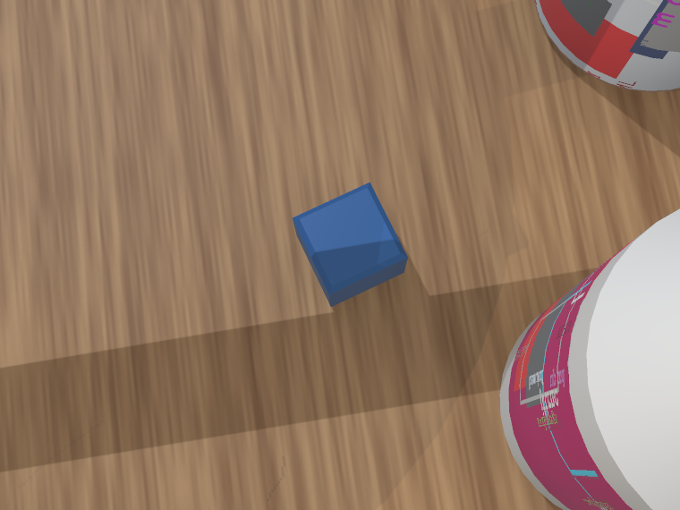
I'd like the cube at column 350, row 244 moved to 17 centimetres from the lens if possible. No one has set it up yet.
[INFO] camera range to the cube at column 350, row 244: 23.7 centimetres.
